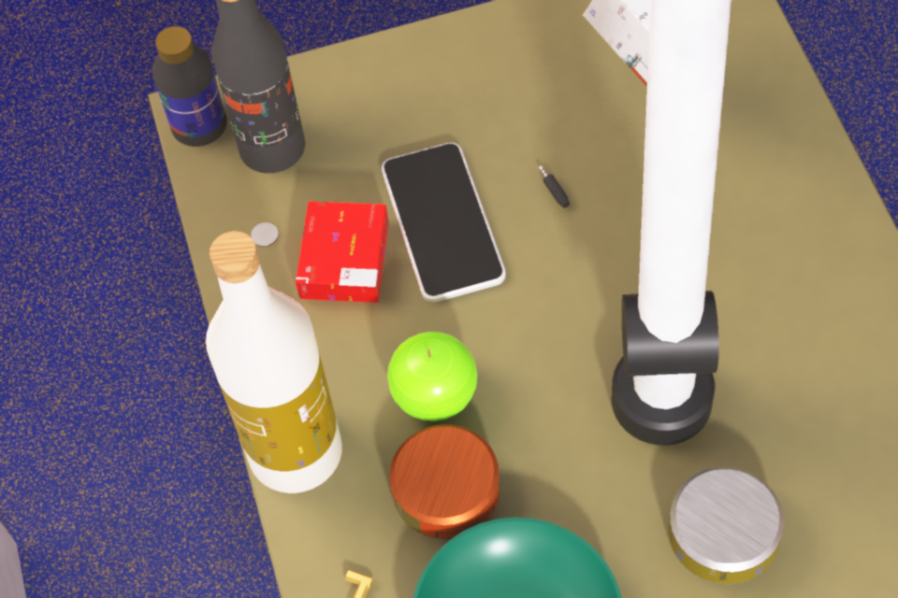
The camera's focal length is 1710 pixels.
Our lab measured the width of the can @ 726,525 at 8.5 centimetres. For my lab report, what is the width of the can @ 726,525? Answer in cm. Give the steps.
Physical size = 8.5 cm (from the question)
No estimate is needed, so the answer is 8.5 cm.
